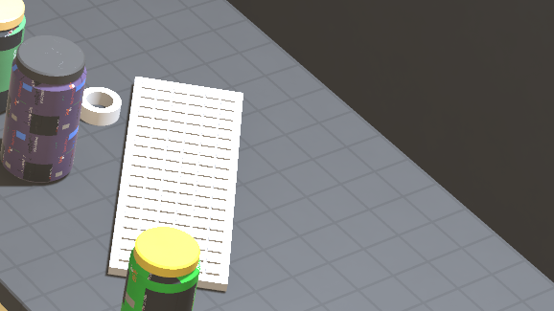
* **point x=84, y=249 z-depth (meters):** 3
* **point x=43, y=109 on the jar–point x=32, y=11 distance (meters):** 0.36
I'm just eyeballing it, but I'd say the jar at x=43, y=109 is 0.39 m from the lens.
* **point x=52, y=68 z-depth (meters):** 2.99
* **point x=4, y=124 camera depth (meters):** 3.07
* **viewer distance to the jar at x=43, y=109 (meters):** 3.01
